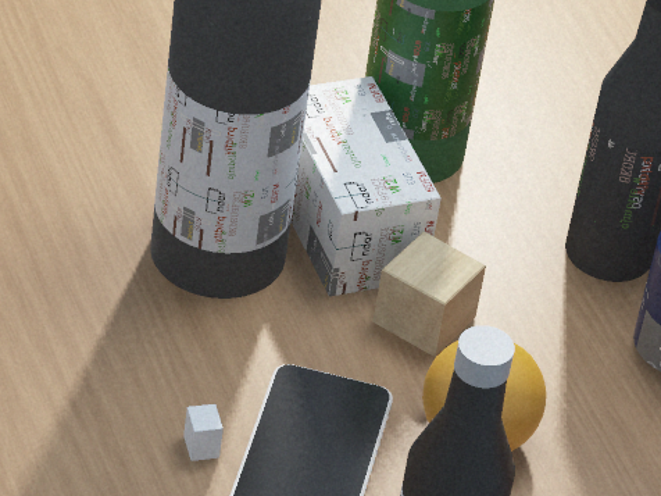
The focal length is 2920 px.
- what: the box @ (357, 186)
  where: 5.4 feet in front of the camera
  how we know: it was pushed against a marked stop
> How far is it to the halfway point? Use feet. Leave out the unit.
2.7
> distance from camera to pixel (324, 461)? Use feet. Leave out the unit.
5.1
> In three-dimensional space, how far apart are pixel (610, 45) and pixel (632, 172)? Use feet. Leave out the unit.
0.8
